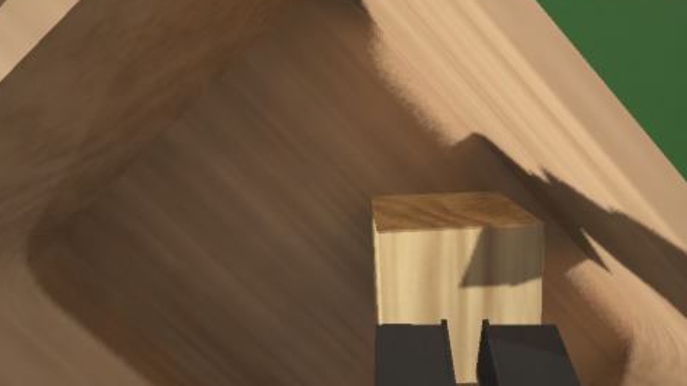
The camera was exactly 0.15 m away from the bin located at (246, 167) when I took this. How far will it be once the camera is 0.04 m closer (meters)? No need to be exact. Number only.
0.11
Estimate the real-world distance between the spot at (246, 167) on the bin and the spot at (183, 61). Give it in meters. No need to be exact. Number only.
0.05
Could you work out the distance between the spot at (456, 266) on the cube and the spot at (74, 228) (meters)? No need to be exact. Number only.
0.12
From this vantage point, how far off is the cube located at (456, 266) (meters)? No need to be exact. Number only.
0.11
